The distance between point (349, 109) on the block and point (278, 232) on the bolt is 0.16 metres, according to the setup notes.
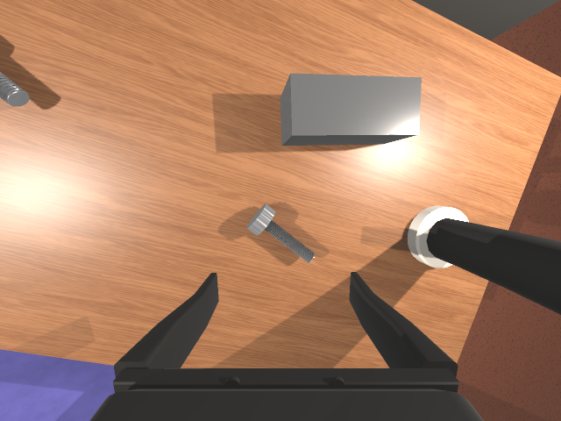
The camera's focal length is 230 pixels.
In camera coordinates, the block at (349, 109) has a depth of 0.24 metres.
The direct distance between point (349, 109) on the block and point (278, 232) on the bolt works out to 0.16 metres.
